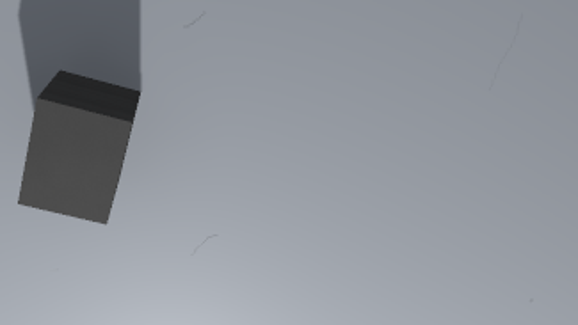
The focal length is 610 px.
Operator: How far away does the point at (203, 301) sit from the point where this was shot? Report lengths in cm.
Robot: 26.9 centimetres.
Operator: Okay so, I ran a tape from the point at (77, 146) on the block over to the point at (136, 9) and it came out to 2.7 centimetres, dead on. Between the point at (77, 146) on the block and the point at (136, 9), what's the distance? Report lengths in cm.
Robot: 2.7 centimetres.
